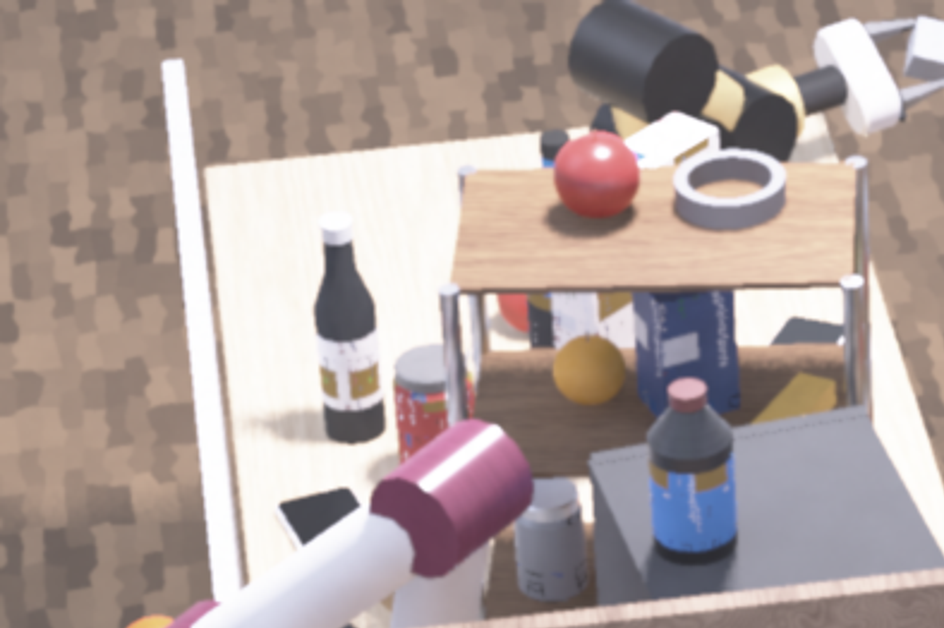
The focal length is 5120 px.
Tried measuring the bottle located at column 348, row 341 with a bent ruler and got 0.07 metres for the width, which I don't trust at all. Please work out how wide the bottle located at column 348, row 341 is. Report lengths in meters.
0.06 metres
